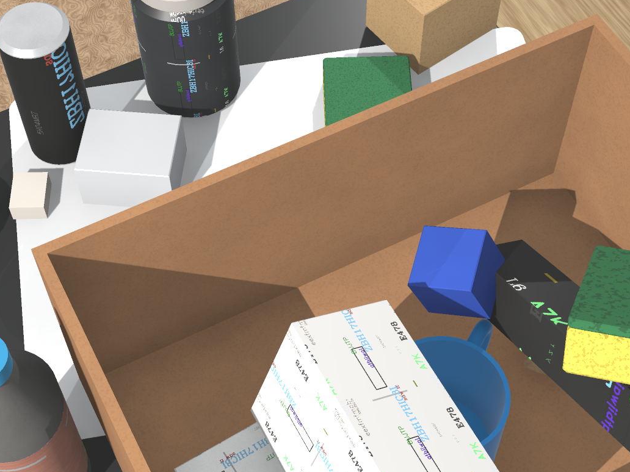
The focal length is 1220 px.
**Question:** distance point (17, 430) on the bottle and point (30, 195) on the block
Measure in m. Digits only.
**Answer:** 0.274

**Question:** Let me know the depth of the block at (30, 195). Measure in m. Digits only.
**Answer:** 0.928

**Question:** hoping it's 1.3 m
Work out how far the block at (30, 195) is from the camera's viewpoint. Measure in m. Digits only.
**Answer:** 0.928

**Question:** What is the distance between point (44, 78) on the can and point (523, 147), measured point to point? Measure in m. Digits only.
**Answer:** 0.349

